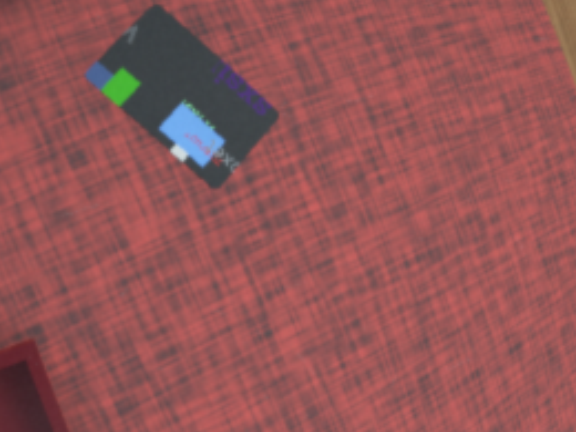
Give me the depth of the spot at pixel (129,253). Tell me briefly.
30.6 cm or so.

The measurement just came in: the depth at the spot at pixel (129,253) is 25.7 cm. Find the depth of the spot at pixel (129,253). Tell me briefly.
The camera is 25.7 cm from the spot at pixel (129,253).

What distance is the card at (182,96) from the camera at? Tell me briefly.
27 cm.

